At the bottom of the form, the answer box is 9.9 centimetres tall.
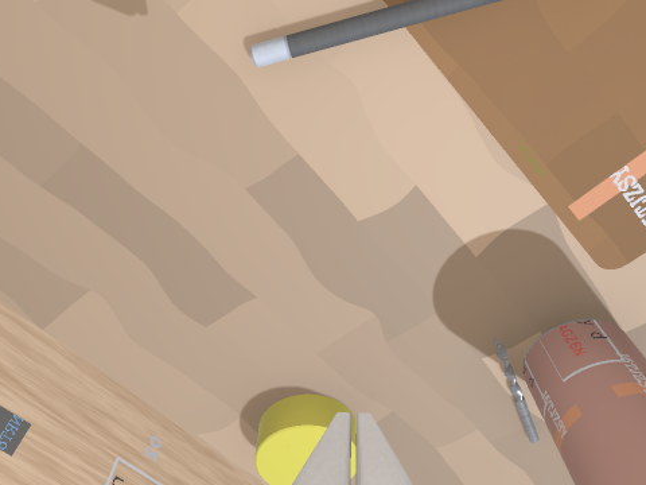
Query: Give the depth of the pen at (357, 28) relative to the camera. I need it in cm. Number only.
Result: 17.2
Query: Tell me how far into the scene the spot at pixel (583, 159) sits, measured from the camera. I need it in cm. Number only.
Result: 20.3
